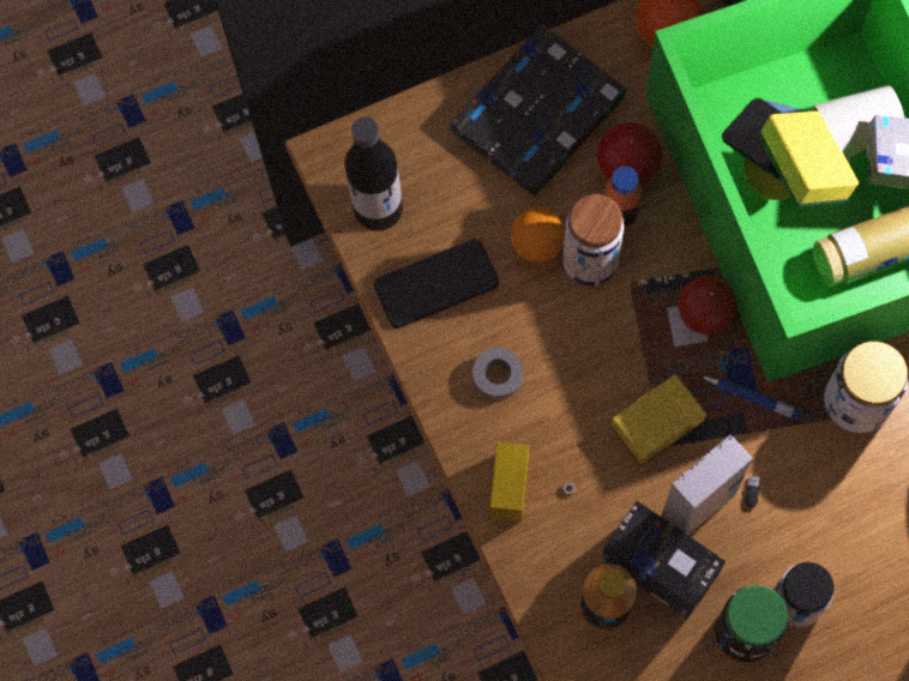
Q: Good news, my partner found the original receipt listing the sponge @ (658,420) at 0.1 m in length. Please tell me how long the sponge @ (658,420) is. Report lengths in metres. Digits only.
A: 0.1
